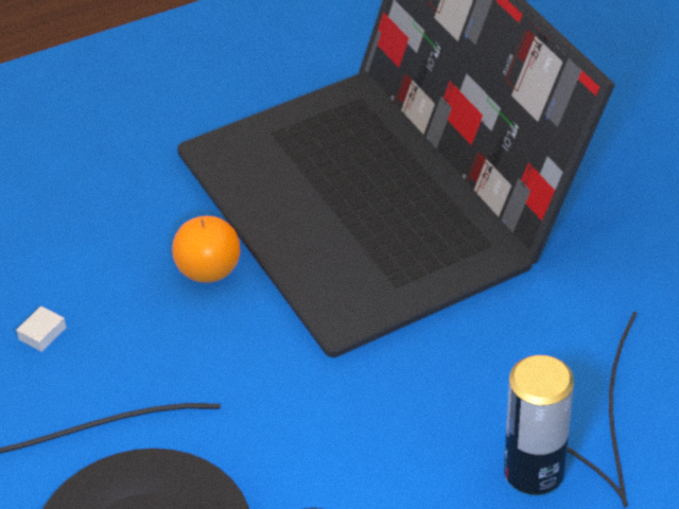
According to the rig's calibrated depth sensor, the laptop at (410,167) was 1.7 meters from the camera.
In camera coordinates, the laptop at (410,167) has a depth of 1.7 meters.
